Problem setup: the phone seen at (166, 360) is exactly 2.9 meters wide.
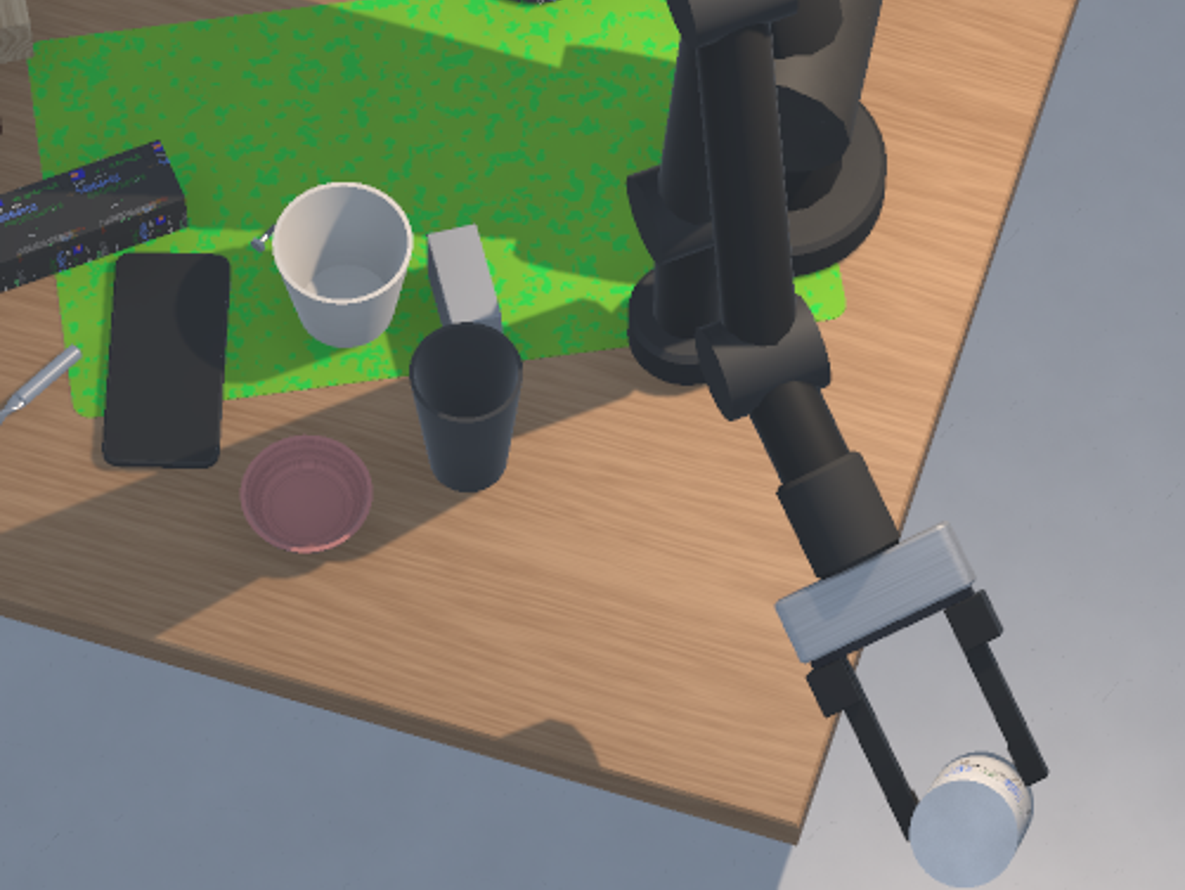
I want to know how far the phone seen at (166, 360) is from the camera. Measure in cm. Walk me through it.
2.9 meters can't be right, so I'll go by the picture.
Real size: about 6.9 cm
Endpoints: (110, 356), (223, 363)
Size in pixels = sqrt((223 - 110)^2 + (363 - 356)^2) = 113 px
Focal length: about 6980 px
Distance = focal length * real size / size in pixels = 6980 * 6.9 / 113 = 426.2 cm
